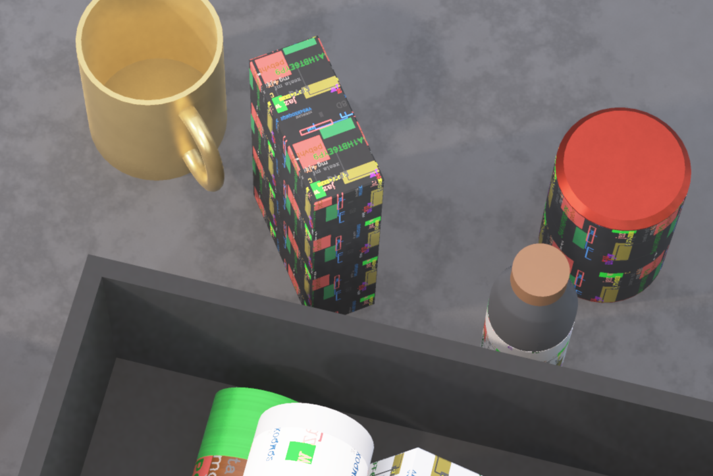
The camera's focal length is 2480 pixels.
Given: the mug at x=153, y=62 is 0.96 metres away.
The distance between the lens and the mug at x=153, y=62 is 0.96 metres.
